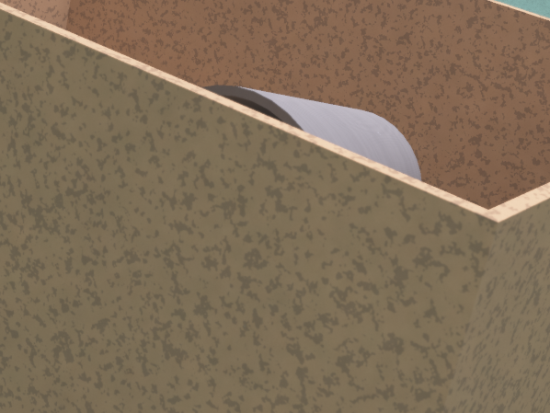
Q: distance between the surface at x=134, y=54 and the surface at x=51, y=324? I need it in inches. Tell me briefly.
approx 12.6 in
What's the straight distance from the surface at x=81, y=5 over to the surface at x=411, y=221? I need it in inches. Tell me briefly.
About 17.1 in.
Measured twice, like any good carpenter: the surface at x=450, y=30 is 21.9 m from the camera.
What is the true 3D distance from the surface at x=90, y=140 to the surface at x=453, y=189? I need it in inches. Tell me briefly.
Just about 10.3 in.
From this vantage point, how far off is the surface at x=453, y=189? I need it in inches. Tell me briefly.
Roughly 22.5 in.
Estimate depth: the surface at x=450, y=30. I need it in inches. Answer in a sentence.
About 21.9 in, going by the photo. Is 21.9 m a typo?
